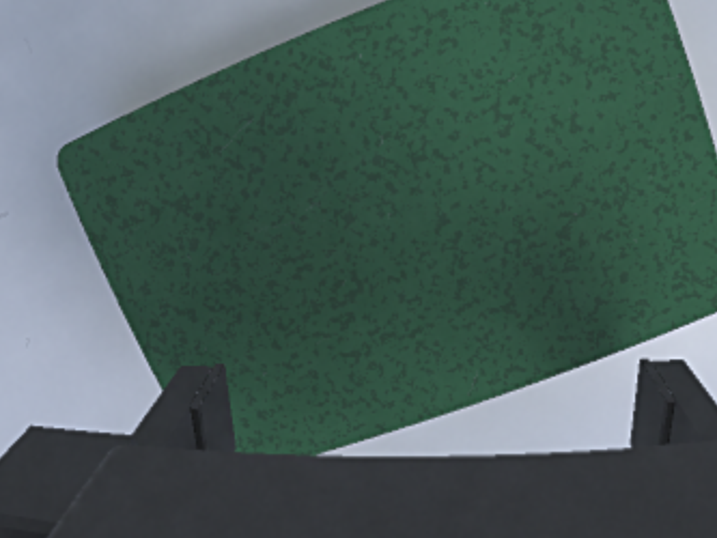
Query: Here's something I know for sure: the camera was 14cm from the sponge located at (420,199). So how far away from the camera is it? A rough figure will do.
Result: 14cm.
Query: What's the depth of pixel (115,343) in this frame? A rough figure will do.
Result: 19cm.
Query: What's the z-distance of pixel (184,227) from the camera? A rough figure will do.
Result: 15cm.
